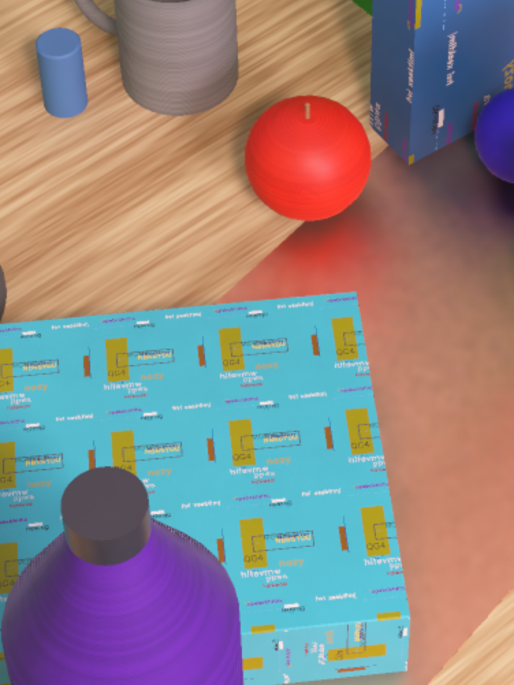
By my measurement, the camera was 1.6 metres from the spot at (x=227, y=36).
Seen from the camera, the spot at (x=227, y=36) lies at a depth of 1.6 metres.
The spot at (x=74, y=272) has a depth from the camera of 1.54 metres.
